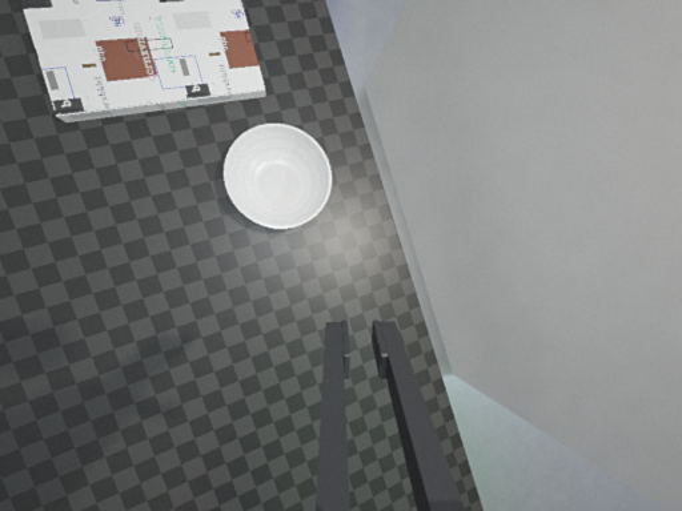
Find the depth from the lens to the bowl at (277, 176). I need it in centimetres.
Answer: 40.3 cm
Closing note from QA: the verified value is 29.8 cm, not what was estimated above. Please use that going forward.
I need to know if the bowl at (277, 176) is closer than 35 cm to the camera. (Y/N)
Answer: Y
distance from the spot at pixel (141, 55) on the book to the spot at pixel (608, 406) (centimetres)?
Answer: 75.4 cm
